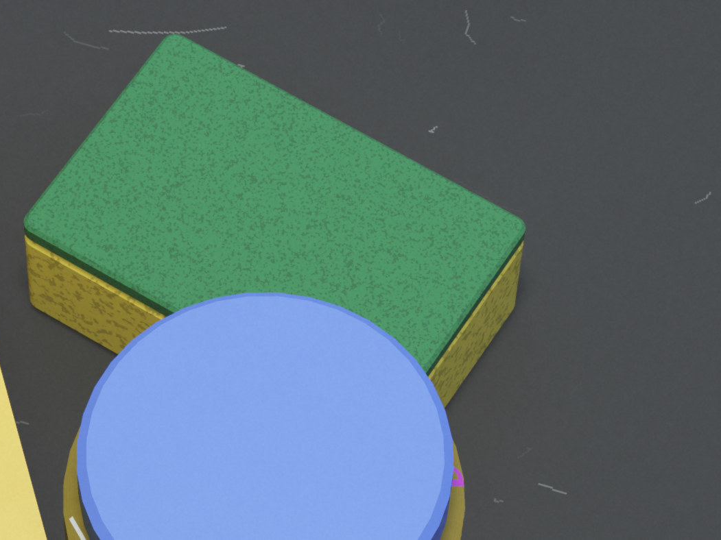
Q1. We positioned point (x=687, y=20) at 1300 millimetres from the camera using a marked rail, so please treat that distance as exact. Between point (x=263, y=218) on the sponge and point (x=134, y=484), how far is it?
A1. 214 millimetres.

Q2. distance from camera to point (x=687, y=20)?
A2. 1300 millimetres.

